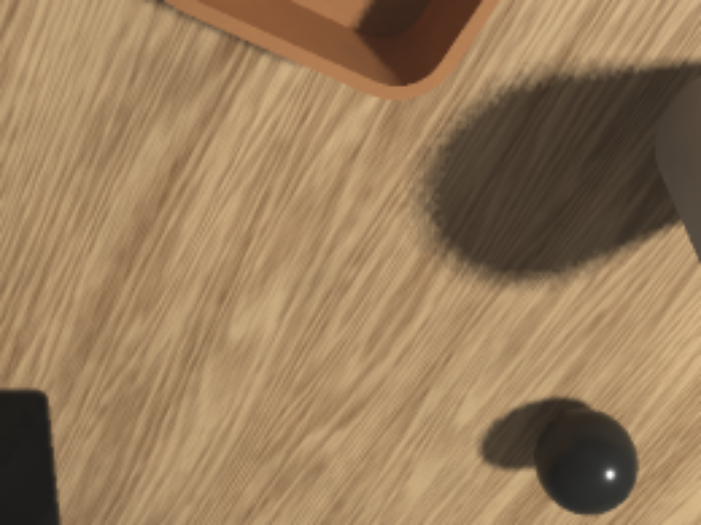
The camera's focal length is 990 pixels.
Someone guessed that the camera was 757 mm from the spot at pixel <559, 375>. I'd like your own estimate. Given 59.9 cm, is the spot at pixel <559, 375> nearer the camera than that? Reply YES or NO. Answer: YES.
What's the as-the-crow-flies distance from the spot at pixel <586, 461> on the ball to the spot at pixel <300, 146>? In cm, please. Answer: Around 17.6 cm, point to point.
